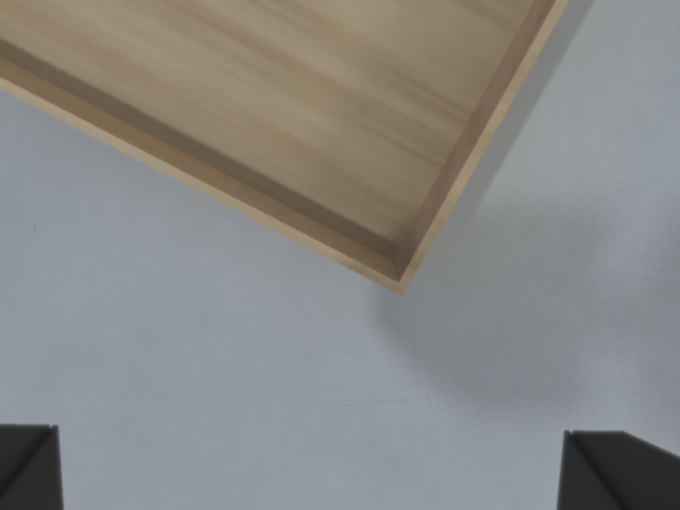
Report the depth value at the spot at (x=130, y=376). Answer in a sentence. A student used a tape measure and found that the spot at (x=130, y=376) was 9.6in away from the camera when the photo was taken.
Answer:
It's 9.6in, as stated.
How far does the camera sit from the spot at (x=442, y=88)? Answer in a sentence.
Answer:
It's 8.8in away.
